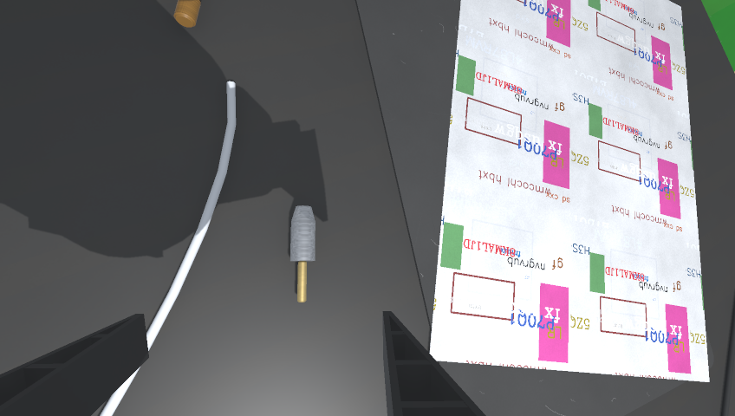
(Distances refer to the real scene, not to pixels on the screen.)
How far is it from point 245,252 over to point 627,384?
About 23.4cm apart.

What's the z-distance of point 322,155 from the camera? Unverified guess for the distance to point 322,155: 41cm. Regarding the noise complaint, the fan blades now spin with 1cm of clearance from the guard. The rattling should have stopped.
Somewhere near 17.6cm.

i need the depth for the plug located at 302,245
The plug located at 302,245 sits about 15.5cm away.

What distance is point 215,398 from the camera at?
It's roughly 14.4cm from the lens.

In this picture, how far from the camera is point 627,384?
About 21.2cm from the camera.

